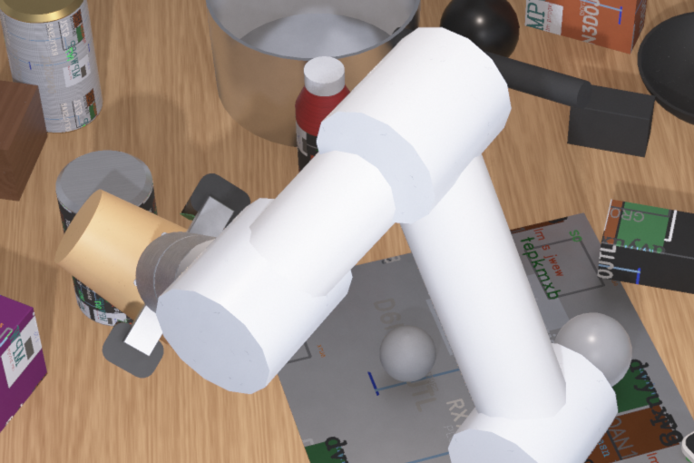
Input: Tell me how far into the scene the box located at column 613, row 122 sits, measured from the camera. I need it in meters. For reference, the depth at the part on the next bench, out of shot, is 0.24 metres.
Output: 1.55
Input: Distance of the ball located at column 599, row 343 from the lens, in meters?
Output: 1.37
